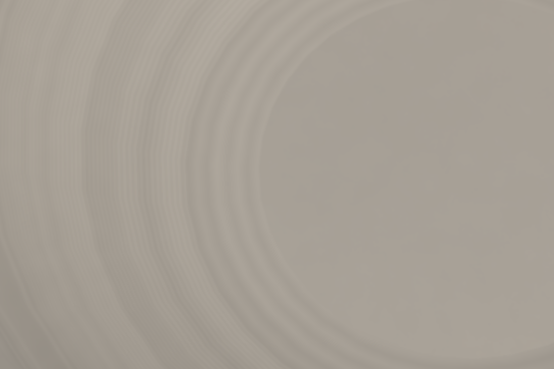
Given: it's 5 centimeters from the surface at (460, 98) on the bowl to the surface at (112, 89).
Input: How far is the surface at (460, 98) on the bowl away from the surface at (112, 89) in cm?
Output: 5 centimeters
